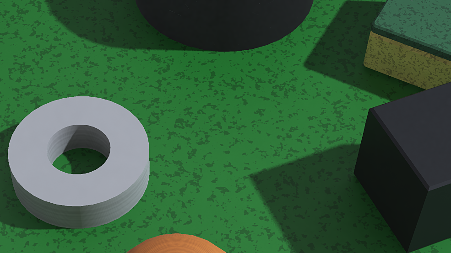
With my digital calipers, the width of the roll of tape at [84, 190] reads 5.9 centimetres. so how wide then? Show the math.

Real span ~ 5.9 cm, as given
There's nothing to calculate: the width is 5.9 cm.
